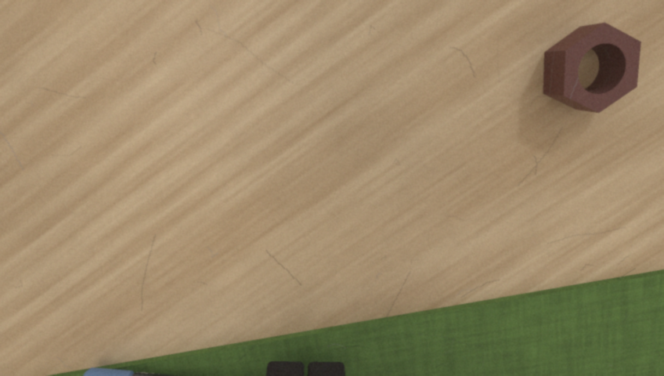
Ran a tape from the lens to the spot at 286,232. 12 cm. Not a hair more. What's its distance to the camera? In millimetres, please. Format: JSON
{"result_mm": 120}
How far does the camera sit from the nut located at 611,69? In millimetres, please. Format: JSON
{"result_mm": 107}
